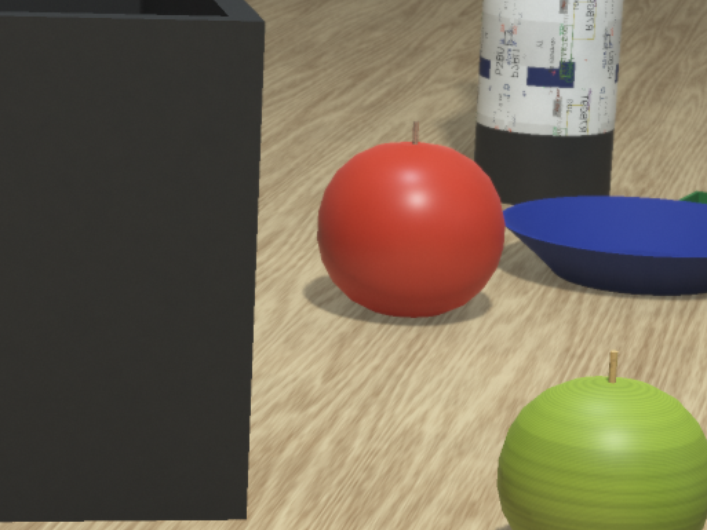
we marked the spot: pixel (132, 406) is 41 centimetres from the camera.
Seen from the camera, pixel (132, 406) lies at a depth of 41 centimetres.
